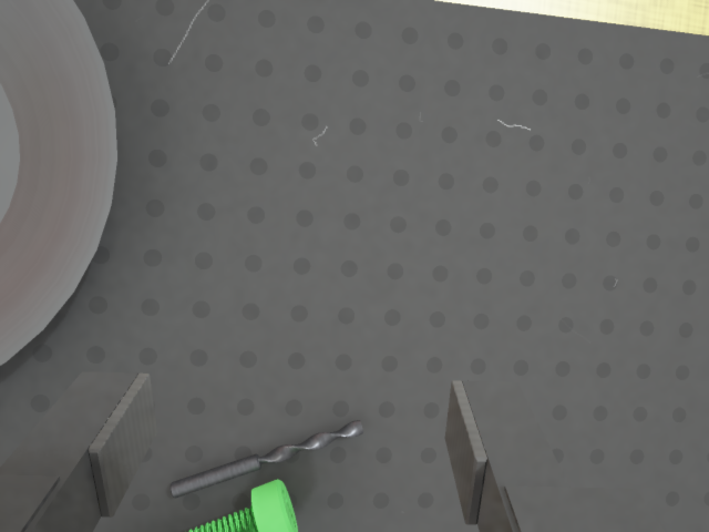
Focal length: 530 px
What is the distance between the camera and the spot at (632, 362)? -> around 23 centimeters
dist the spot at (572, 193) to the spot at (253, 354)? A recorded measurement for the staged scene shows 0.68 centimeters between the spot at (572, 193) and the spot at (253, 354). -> Roughly 14.9 centimeters. The 0.68 centimeters figure must have the wrong number or unit.
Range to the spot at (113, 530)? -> around 20.3 centimeters
